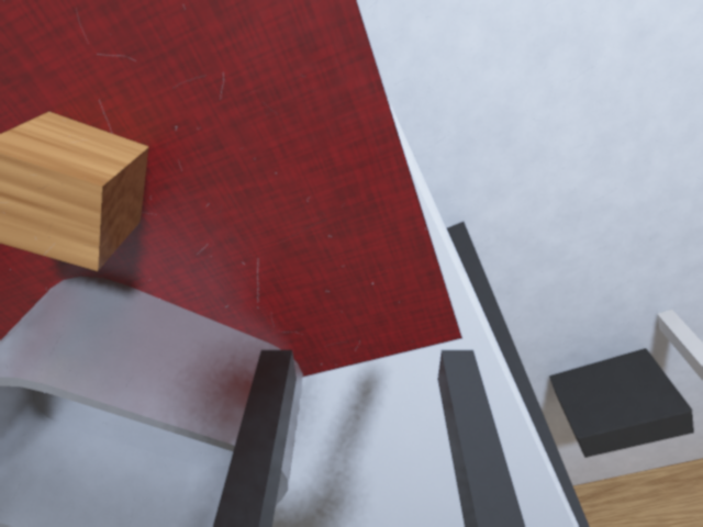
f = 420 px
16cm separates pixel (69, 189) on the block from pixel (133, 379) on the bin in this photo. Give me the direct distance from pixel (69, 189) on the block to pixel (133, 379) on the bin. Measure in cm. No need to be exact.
Based on your figure, 16cm.
